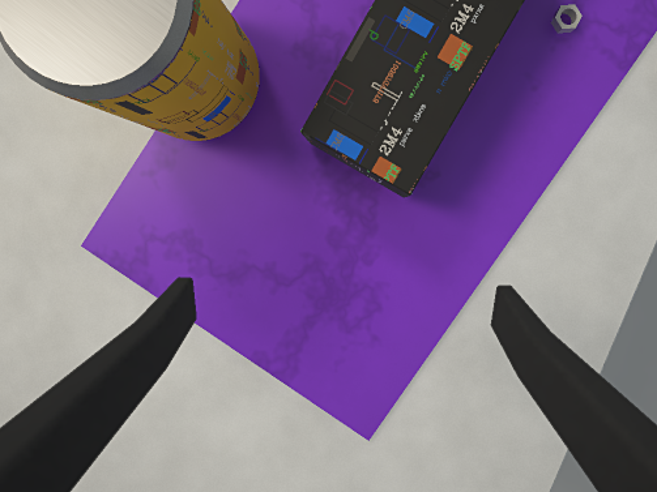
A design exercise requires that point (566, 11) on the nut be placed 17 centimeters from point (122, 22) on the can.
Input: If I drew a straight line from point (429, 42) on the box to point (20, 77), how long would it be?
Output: Roughly 23.9 centimeters.
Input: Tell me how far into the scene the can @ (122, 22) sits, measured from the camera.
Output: About 16.3 centimeters.
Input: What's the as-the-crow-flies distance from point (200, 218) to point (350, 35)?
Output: Looks like 13.8 centimeters.
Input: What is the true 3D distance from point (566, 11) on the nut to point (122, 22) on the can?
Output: It's about 22.8 centimeters.
